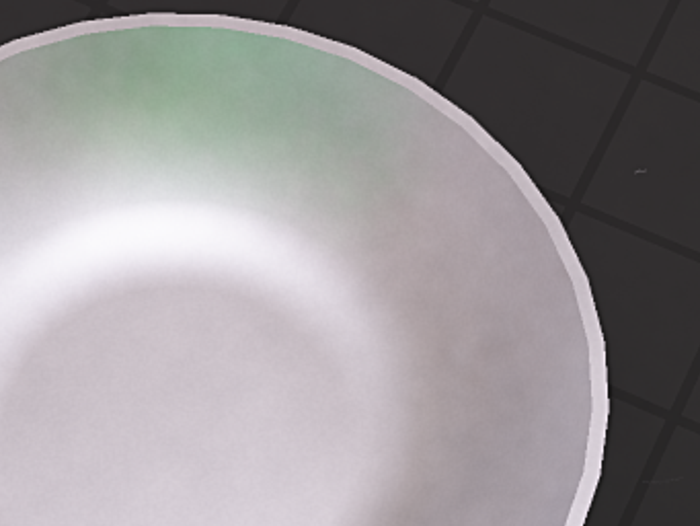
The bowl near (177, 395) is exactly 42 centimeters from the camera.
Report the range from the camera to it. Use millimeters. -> 420
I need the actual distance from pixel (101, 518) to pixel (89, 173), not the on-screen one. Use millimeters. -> 52
